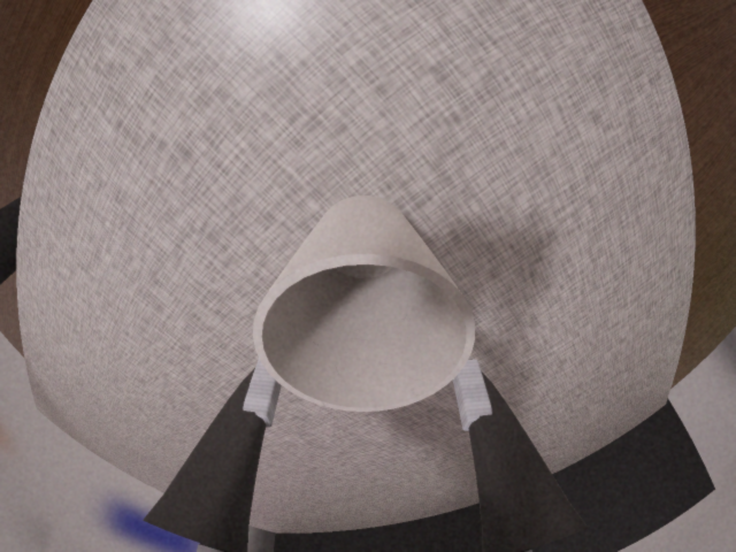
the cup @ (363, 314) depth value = 15 centimeters
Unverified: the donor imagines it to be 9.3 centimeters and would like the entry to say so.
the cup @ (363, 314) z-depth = 15 centimeters
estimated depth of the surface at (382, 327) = 14.2 centimeters
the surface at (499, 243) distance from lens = 16.3 centimeters
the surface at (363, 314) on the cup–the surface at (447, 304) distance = 5.5 centimeters
